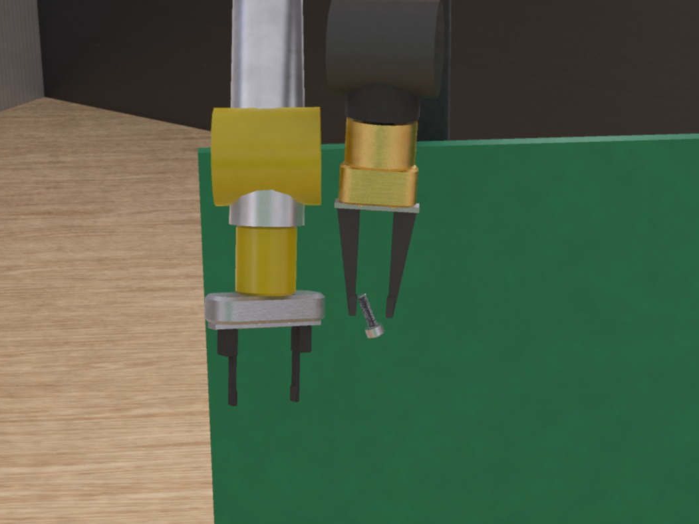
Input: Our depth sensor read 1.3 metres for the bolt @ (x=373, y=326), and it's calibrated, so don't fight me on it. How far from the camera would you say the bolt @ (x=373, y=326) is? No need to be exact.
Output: 1.3 metres
